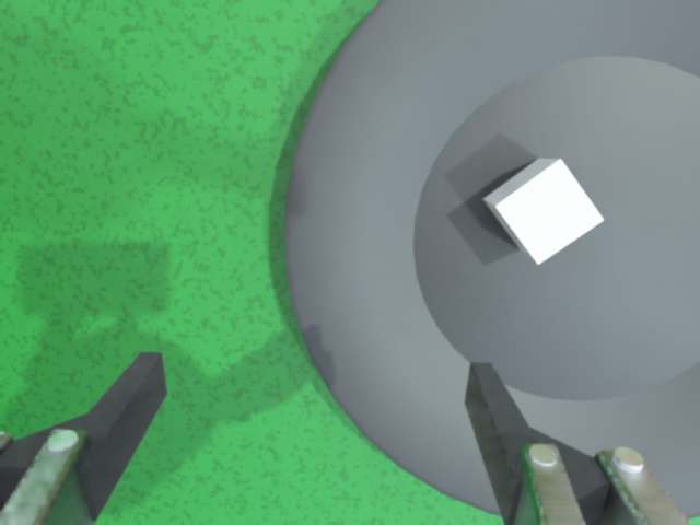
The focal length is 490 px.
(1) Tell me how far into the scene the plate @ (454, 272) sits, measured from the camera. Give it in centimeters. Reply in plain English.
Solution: The z-distance from the camera to the plate @ (454, 272) is 22.8 cm.
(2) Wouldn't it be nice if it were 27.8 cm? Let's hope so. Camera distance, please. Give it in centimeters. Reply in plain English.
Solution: Seen from the camera, the plate @ (454, 272) lies at a depth of 22.8 cm.
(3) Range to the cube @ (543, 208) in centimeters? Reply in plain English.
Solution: The camera sees the cube @ (543, 208) at a depth of 18.9 cm.
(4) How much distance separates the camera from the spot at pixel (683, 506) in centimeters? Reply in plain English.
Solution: The camera is separated from the spot at pixel (683, 506) by 22.4 cm.
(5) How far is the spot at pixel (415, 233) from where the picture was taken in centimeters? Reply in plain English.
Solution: The camera sees the spot at pixel (415, 233) at a depth of 22.5 cm.
